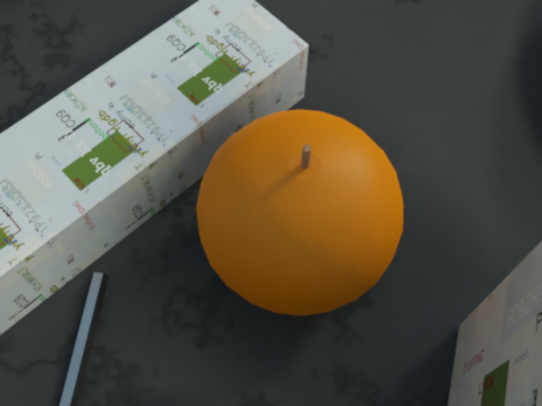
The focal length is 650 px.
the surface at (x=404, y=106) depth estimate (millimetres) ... 286
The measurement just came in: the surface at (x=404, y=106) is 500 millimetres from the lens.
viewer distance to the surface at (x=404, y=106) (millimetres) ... 500
